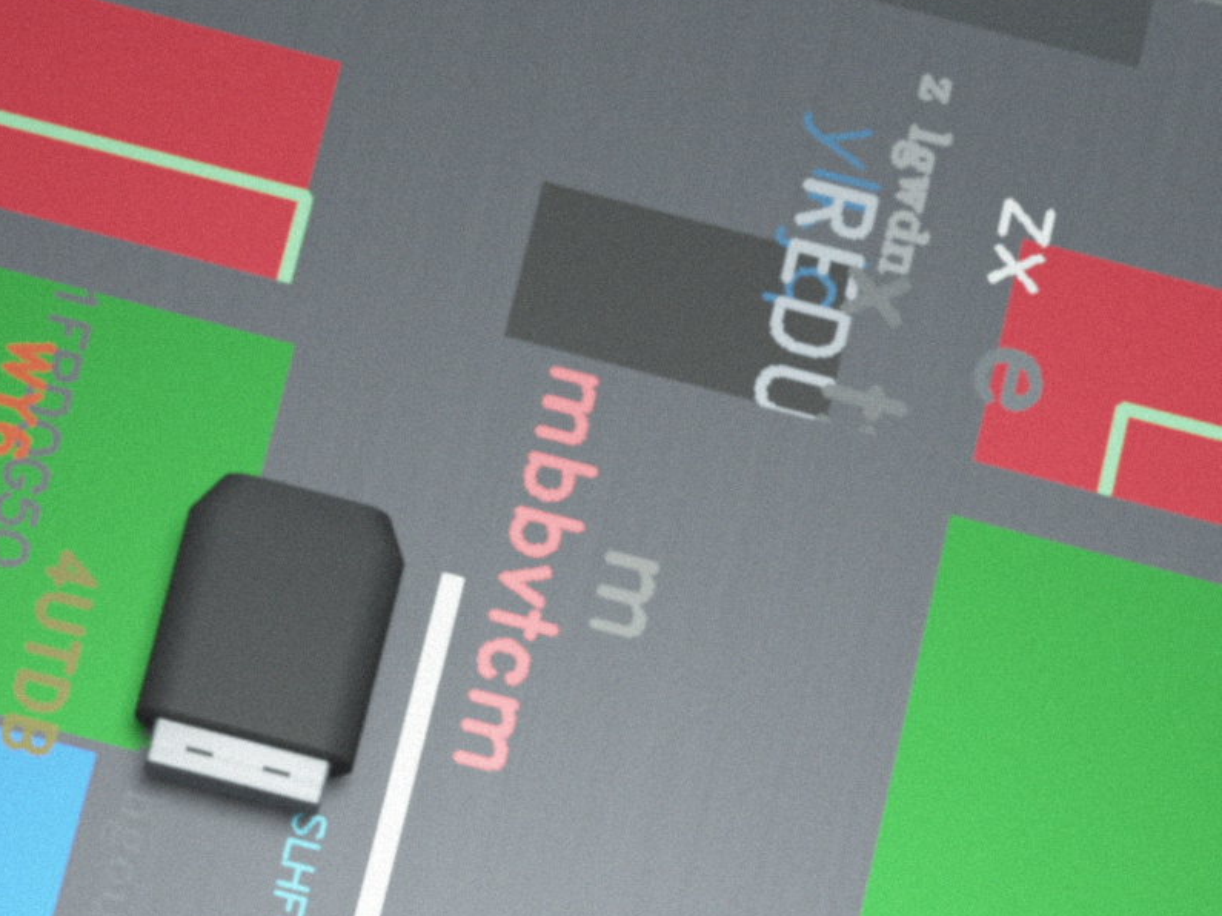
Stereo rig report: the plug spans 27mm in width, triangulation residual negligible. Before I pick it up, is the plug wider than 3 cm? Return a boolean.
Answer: false
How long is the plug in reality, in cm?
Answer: approximately 3.9 cm
